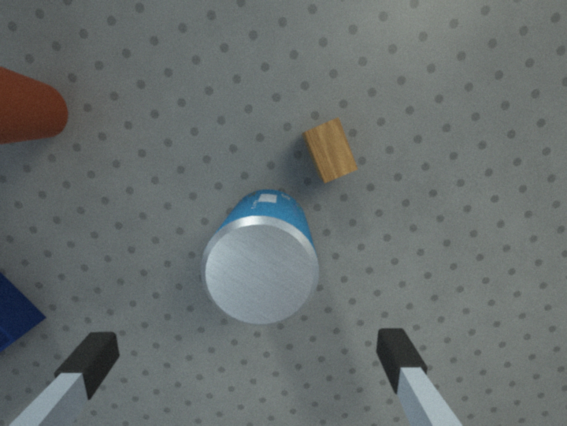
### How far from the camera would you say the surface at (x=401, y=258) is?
12 inches

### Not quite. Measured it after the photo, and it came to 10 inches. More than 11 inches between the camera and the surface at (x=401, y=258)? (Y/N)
N

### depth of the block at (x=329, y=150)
8 inches

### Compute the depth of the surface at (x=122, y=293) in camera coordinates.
10 inches

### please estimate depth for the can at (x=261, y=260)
6 inches

